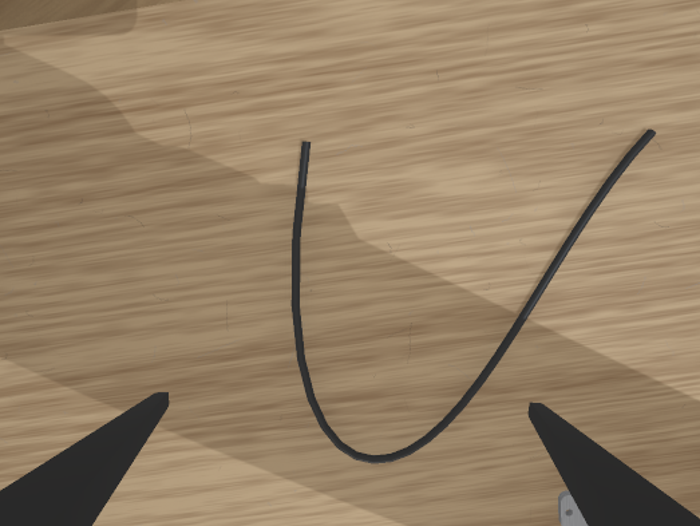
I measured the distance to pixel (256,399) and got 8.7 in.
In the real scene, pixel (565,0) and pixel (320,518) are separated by 10.7 in, point to point.
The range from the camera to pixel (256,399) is 8.7 in.
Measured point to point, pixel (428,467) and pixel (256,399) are 3.7 in apart.
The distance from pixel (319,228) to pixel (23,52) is 5.7 in.
